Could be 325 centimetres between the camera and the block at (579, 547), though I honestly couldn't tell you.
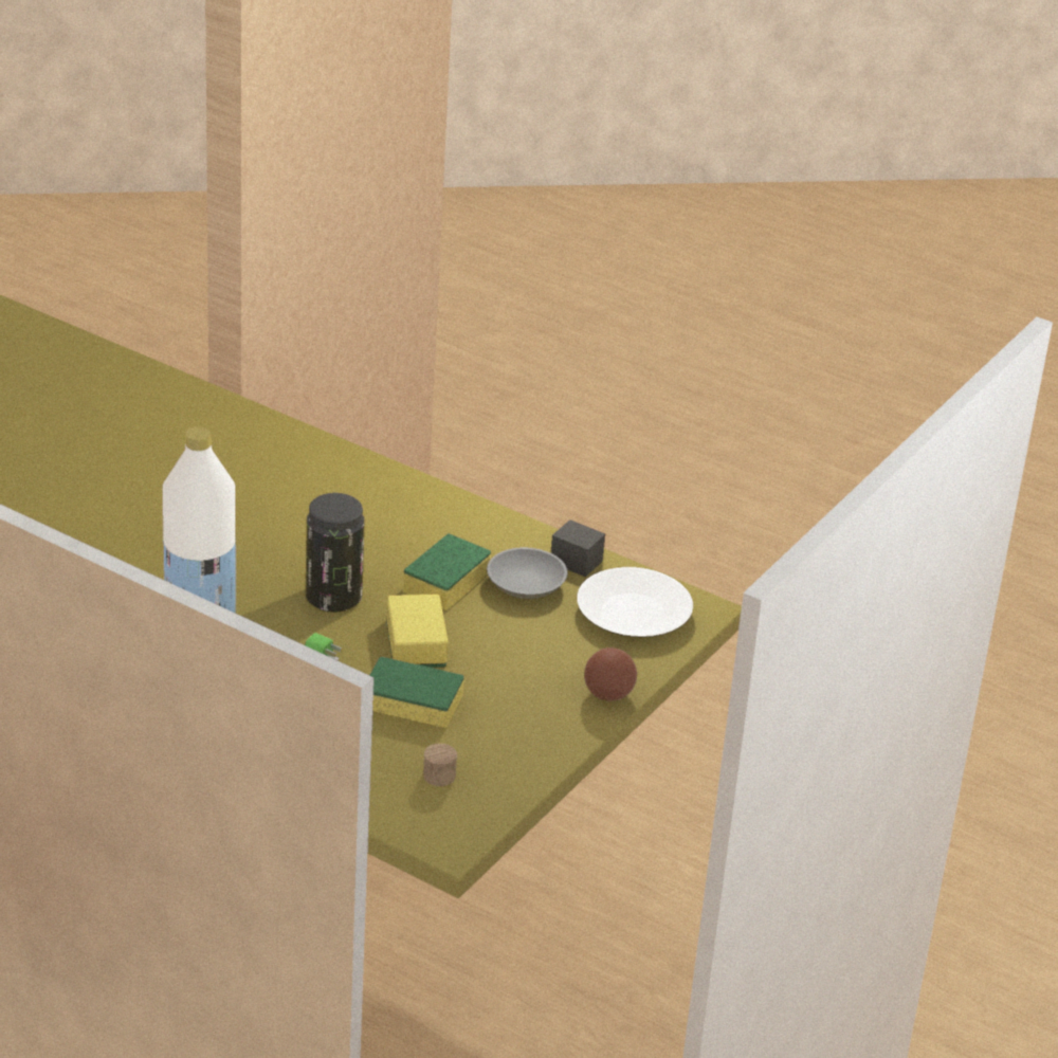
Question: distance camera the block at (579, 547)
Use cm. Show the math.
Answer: True size ≈ 7.4 cm
Edge pixels: (551, 537), (602, 558)
Size in the image = √((602 − 551)² + (558 − 537)²) = 55 px
Focal length ≈ 2670 px
Depth = focal length × true size ÷ size in the image = 2670 × 7.4 ÷ 55 = 359.2 cm
